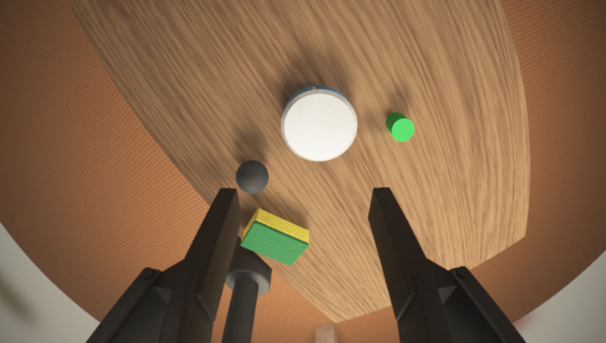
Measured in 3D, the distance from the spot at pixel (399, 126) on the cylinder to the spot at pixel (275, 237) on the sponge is 0.225 m.
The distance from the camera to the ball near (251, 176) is 0.296 m.
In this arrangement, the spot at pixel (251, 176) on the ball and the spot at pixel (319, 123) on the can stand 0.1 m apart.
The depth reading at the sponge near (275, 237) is 0.345 m.
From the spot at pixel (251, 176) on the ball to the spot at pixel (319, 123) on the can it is 0.1 m.
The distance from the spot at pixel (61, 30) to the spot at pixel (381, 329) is 3.277 m.
